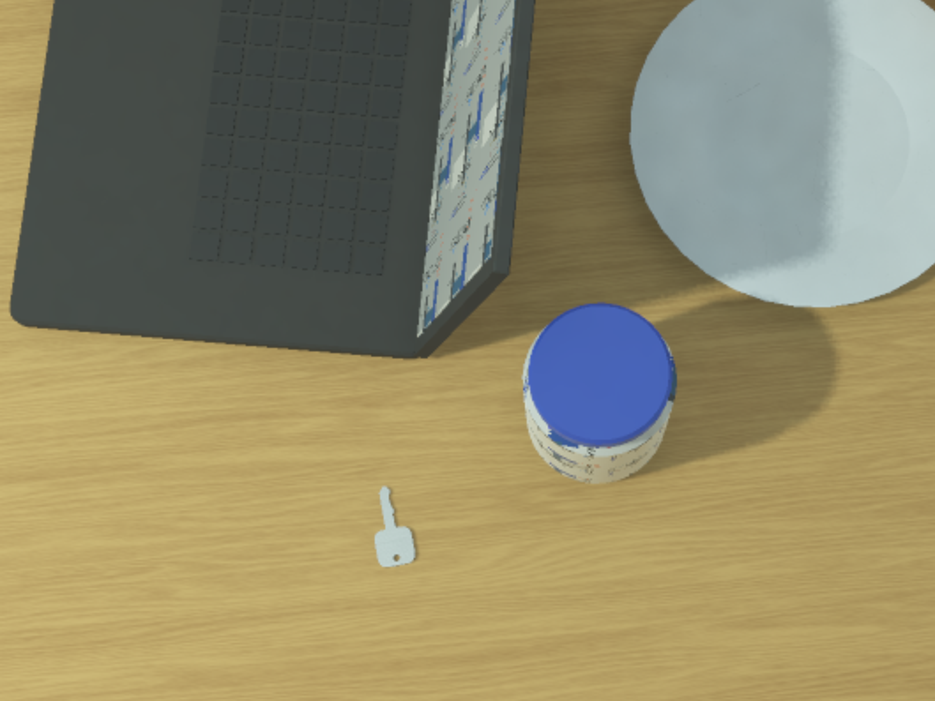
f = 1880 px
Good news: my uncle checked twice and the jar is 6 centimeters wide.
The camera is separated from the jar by 75 centimeters.
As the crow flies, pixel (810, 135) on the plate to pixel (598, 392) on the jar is 20 centimeters.
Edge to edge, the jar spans 6 centimeters.
